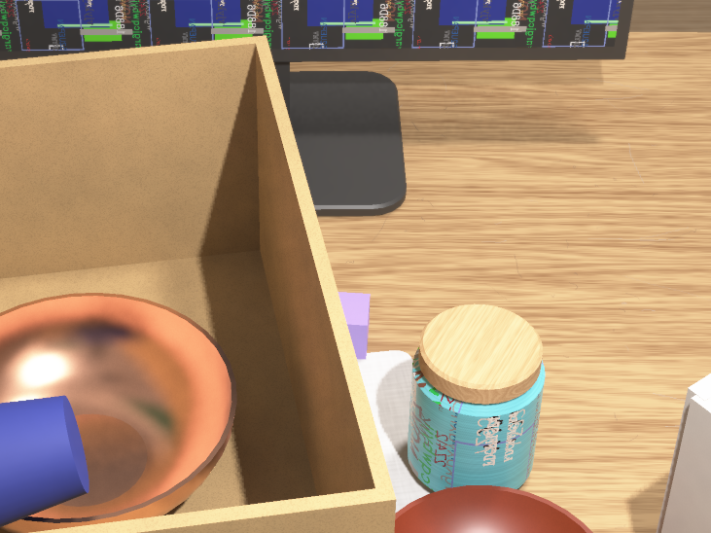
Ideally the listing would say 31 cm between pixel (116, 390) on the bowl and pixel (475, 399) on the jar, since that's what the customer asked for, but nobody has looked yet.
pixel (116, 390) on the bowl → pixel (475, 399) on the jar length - 24 cm
